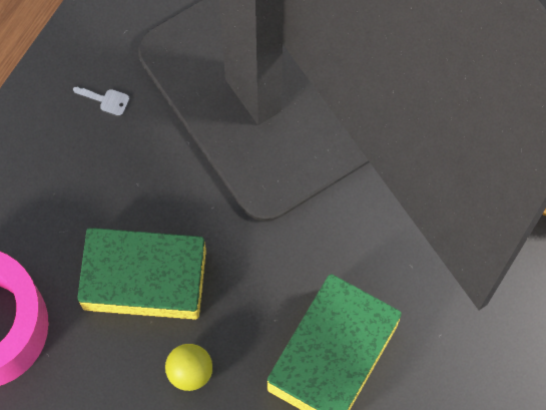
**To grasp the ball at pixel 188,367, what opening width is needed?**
approx. 3.8 cm

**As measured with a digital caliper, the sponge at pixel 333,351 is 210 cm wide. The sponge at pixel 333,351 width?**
About 7 cm, going by the photo. Is 210 cm a typo?

